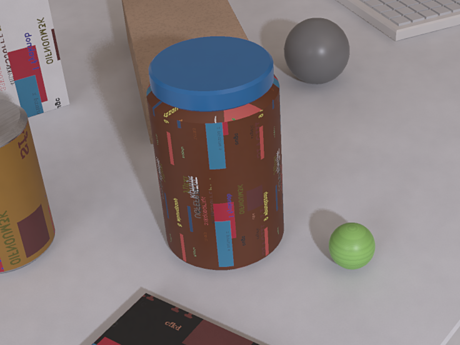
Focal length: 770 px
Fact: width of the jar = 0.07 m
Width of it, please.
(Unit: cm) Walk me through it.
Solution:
True size = 7.0 cm, as given
Answer: 7.0 cm
